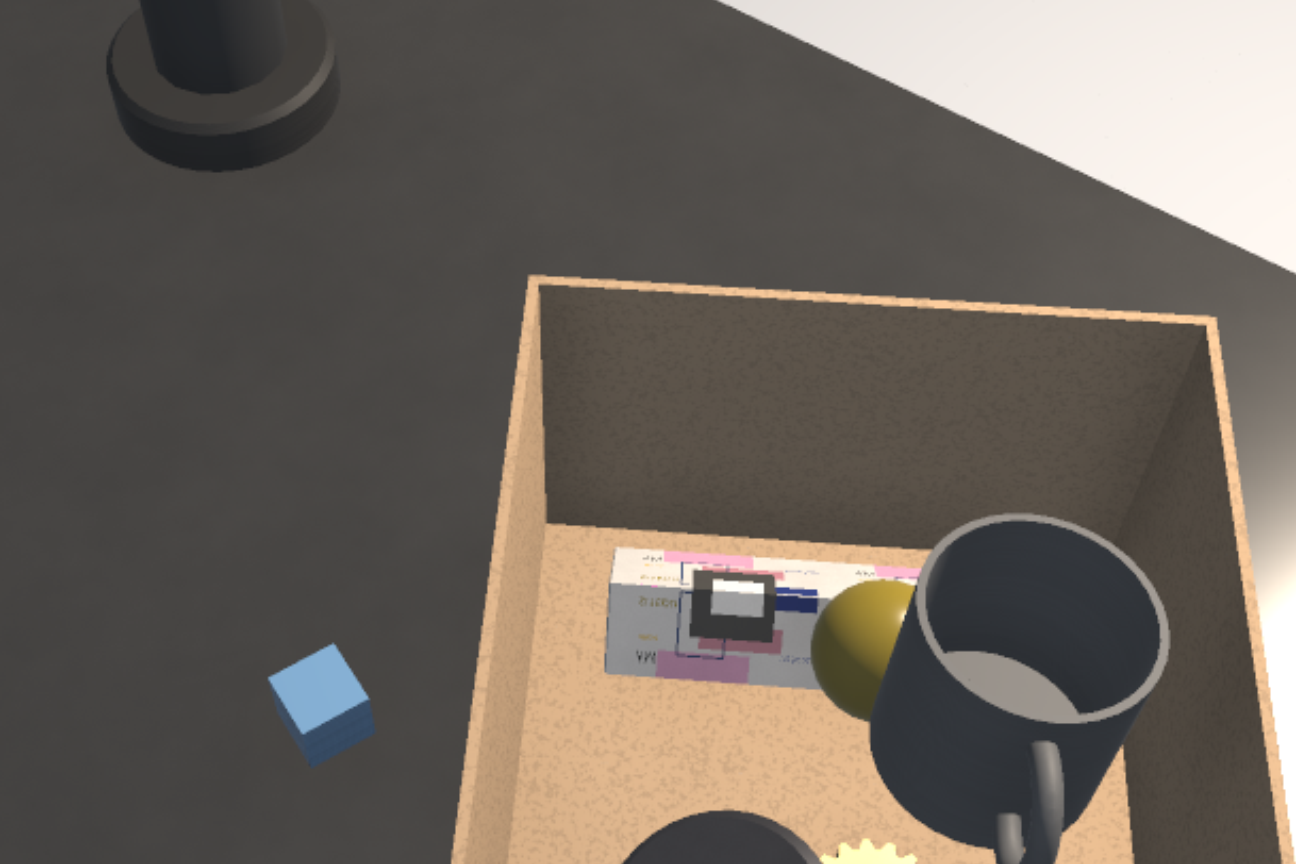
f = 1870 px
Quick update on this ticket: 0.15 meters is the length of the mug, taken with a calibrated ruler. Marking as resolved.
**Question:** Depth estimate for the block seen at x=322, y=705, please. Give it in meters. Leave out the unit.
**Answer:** 0.996

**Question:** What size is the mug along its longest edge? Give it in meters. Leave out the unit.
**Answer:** 0.15

